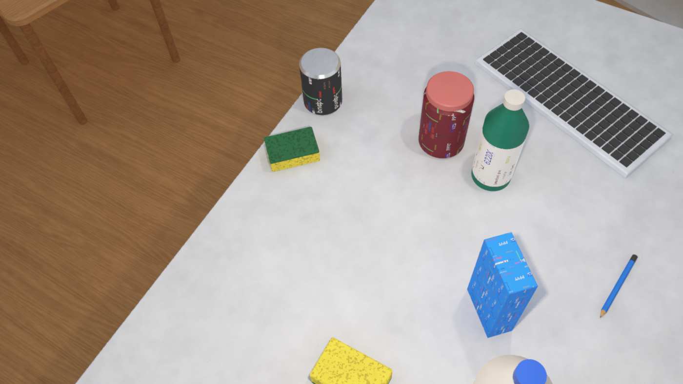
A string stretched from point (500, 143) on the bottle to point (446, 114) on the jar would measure 4.1 inches.
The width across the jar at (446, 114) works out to 3.1 inches.
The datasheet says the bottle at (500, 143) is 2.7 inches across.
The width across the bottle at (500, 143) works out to 2.7 inches.
